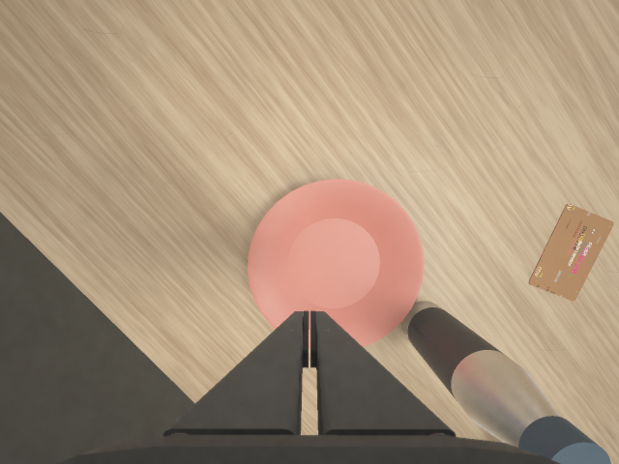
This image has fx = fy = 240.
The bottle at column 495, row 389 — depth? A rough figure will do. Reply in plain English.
Close to 0.13 metres.
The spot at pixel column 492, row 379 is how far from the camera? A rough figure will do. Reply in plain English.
Close to 0.14 metres.
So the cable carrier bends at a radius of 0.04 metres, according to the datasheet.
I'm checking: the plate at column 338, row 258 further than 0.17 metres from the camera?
yes
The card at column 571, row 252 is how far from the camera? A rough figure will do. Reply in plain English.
0.23 metres from the camera.
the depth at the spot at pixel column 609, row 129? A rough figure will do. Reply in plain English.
Roughly 0.22 metres.
